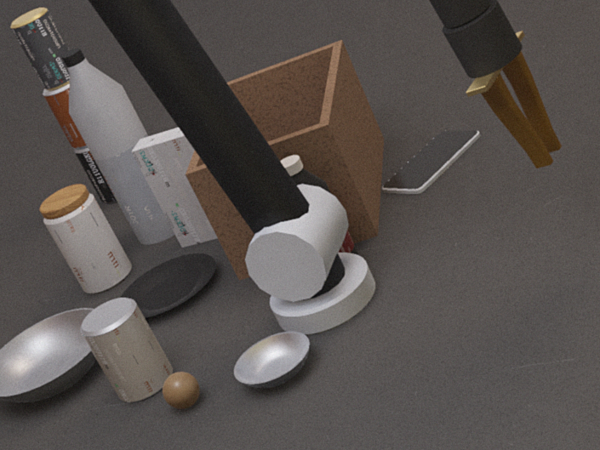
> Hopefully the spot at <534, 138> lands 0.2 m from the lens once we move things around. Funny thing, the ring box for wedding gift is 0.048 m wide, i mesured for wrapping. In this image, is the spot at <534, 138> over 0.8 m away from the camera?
yep
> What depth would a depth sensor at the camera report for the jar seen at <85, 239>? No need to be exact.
1.7 m
